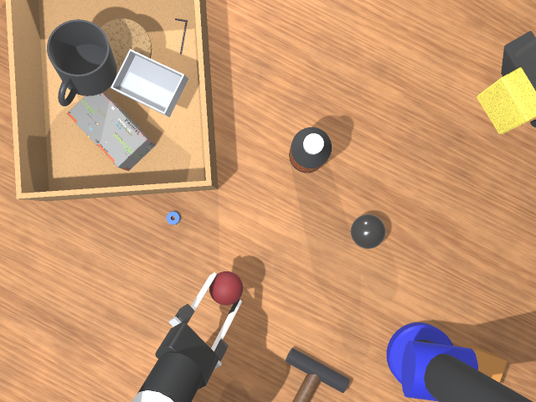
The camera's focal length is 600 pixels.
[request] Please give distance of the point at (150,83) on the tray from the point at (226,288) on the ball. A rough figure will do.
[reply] about 14 inches
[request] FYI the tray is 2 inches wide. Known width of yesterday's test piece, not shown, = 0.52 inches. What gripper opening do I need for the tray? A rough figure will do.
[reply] 2 inches
